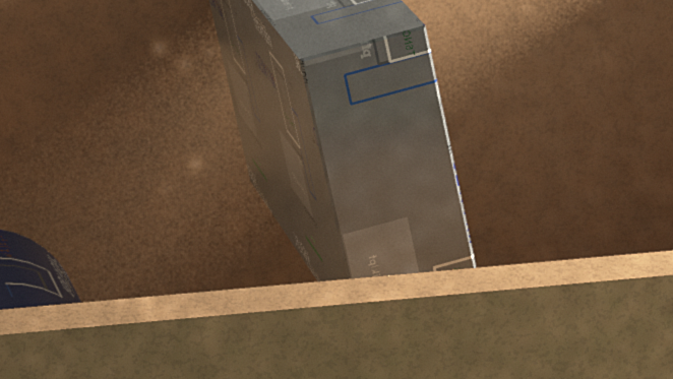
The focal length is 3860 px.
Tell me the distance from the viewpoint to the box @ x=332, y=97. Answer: Looks like 43.5 inches.
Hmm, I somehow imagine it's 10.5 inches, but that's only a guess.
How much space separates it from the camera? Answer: About 43.5 inches from the camera.
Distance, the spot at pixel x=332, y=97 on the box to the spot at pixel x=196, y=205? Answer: ~8.2 inches
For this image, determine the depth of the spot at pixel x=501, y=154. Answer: 52.1 inches.
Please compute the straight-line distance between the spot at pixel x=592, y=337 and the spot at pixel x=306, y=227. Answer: Roughly 5.6 inches.
